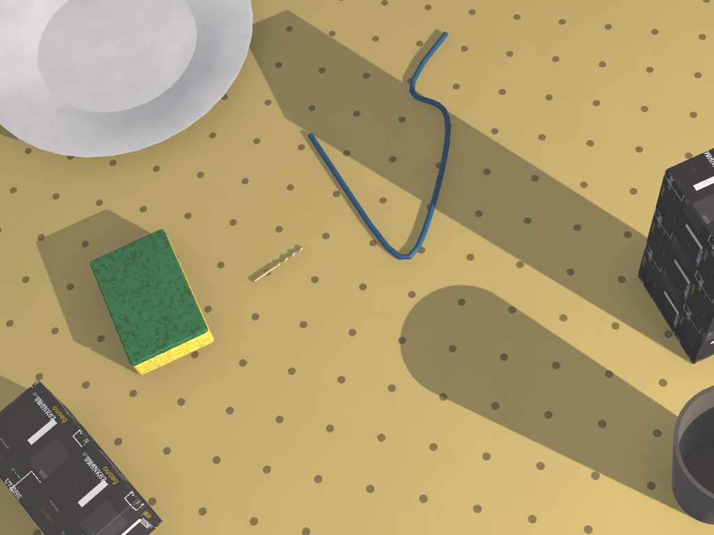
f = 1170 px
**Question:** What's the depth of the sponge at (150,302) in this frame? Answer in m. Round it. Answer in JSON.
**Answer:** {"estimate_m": 0.96}

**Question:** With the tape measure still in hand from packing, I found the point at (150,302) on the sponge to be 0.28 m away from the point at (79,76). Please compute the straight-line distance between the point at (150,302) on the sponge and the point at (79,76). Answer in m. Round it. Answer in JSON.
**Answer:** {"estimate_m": 0.28}

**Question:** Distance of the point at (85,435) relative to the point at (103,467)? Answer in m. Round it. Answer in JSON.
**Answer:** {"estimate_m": 0.04}

